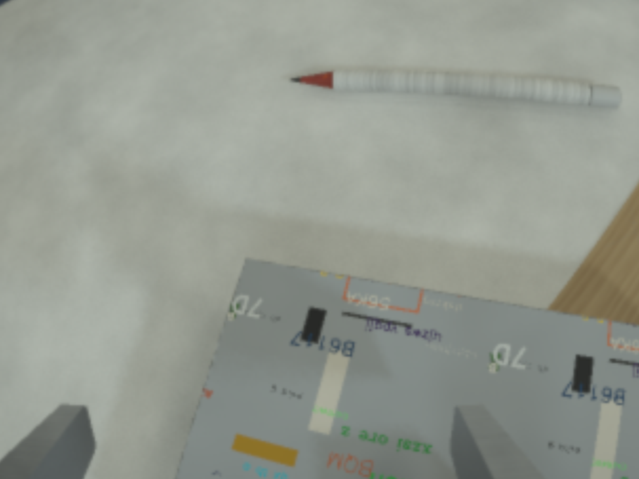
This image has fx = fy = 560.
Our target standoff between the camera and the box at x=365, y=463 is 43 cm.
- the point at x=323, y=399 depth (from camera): 14.8 cm
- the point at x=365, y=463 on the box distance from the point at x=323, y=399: 2.1 cm
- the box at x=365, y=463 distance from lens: 13.8 cm
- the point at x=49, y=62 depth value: 29.3 cm
